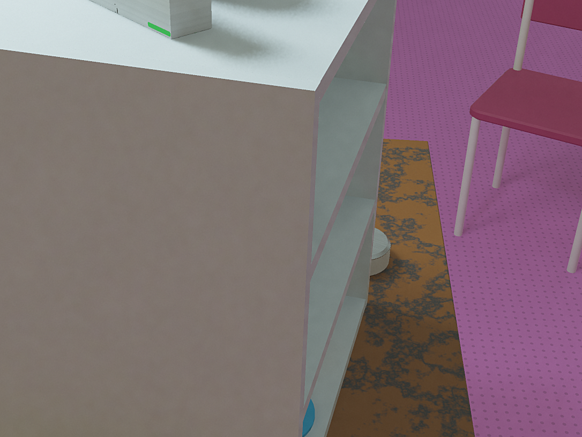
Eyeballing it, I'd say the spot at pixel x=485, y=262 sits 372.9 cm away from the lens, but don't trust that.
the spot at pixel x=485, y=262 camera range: 271.7 cm
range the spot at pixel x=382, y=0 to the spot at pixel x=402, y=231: 44 cm
